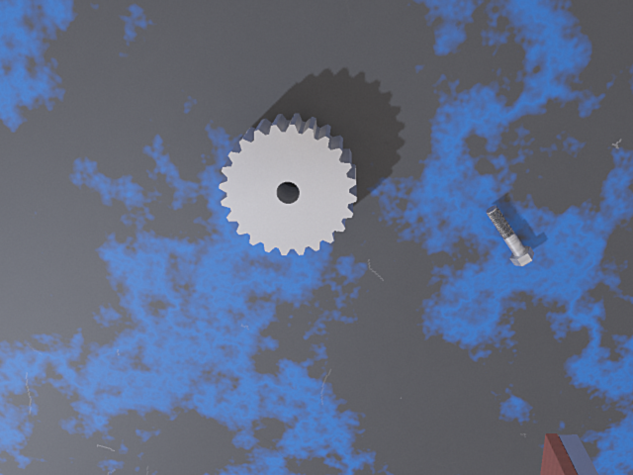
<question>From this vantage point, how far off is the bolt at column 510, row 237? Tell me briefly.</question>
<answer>About 0.23 metres.</answer>
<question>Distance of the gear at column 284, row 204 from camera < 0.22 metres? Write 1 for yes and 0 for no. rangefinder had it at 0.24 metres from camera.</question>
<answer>0</answer>
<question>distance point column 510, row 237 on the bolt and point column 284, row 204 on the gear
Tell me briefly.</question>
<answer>0.1 metres</answer>
